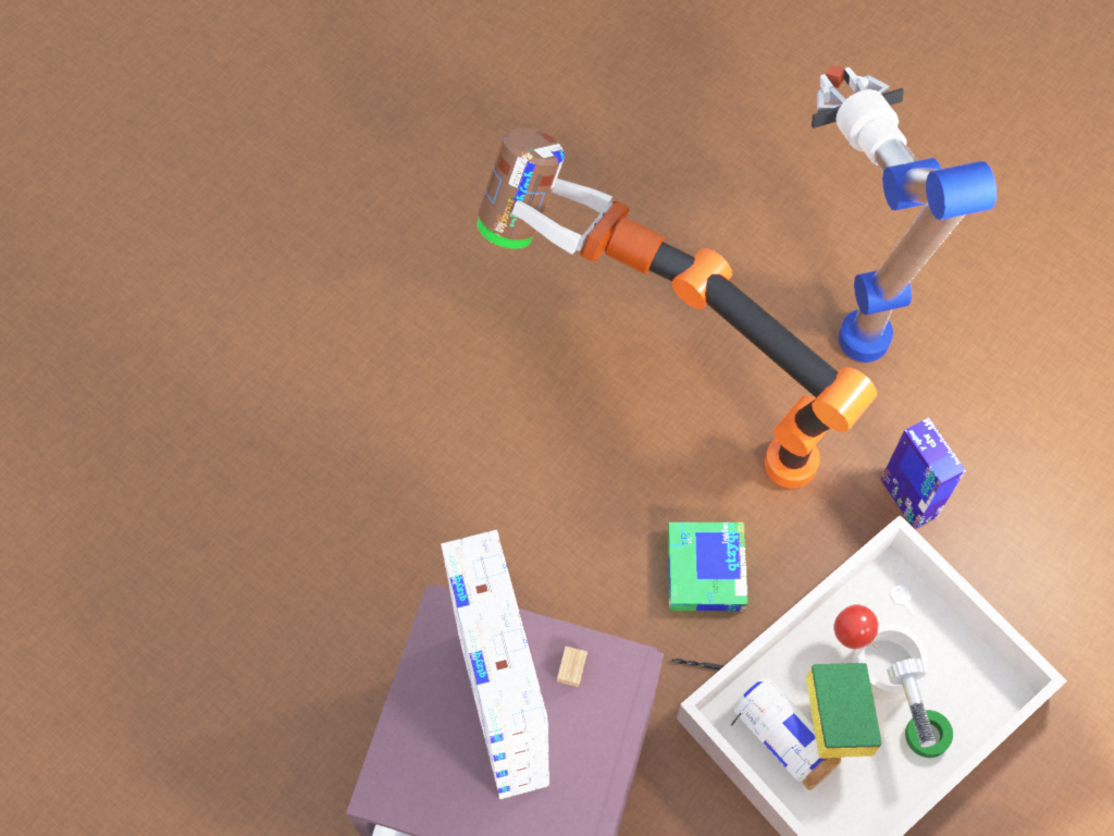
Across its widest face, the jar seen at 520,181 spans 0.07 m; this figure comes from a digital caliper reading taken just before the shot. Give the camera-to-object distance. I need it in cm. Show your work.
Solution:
Physical size: about 7.0 cm, as given
Opposite edges: (489, 178), (548, 197)
Size in pixels = sqrt((548 - 489)^2 + (197 - 178)^2) = 62 px
Focal length: about 1570 px
Depth = focal length * physical size / size in pixels = 1570 * 7.0 / 62 = 177.3 cm
